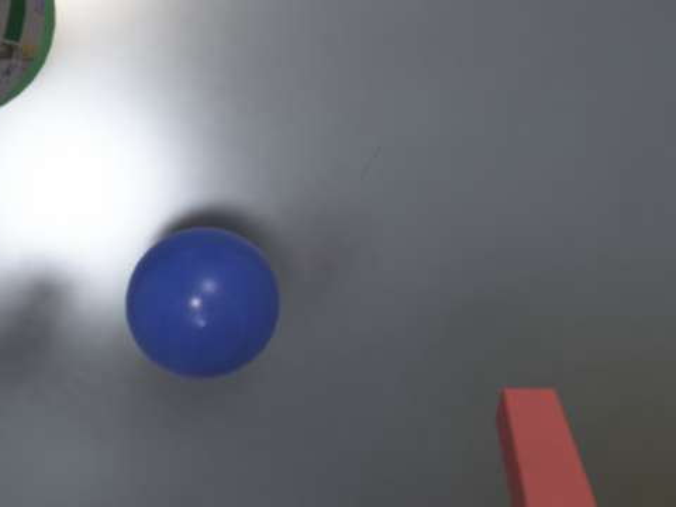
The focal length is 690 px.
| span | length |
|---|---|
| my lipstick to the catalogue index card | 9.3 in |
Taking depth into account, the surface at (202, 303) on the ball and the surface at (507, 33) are 4.7 in apart.
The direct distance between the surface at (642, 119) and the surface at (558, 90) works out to 1.2 in.
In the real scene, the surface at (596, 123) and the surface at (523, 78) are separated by 1.1 in, point to point.
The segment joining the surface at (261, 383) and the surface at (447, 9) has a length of 4.9 in.
